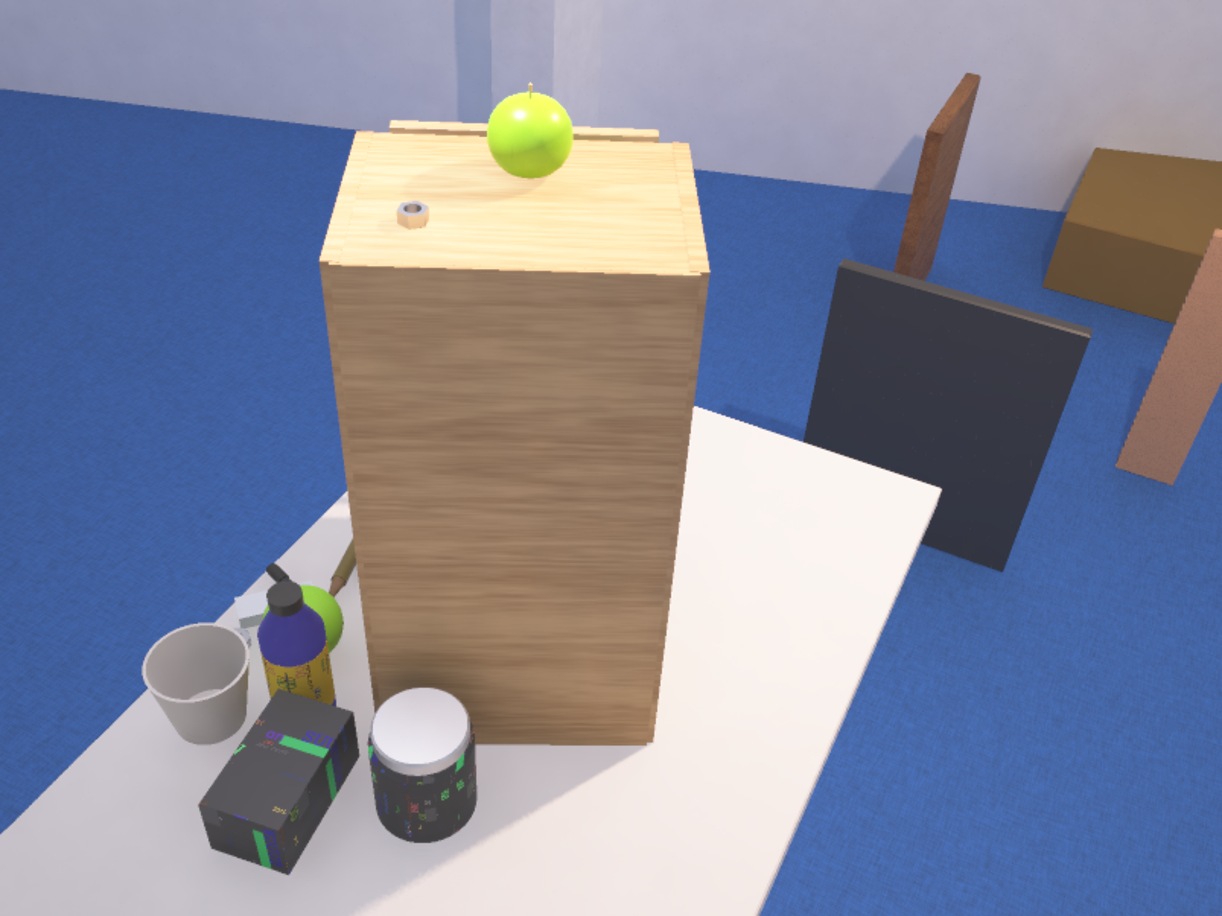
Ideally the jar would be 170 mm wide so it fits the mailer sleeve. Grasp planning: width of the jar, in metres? I'd say 0.085 m.
